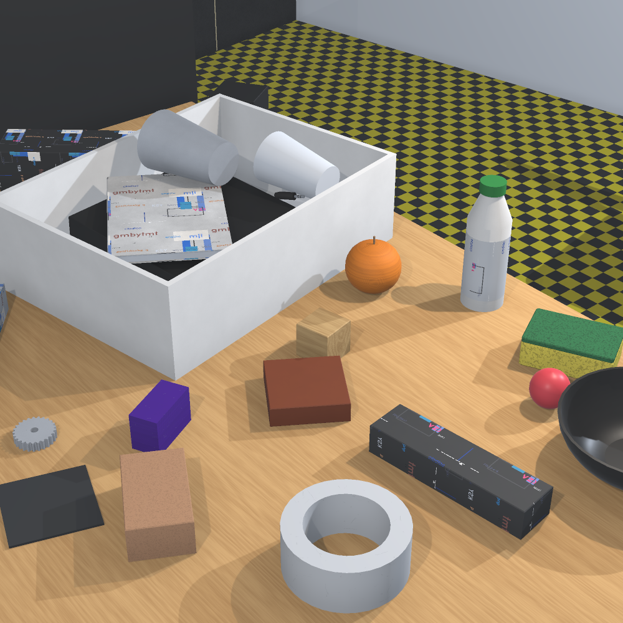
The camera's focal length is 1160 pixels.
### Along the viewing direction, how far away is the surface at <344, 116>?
about 159.8 inches

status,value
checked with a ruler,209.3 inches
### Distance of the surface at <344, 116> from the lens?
209.3 inches

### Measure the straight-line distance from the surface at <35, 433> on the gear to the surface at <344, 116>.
about 156.6 inches

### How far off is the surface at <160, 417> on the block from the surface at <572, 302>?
about 108.8 inches

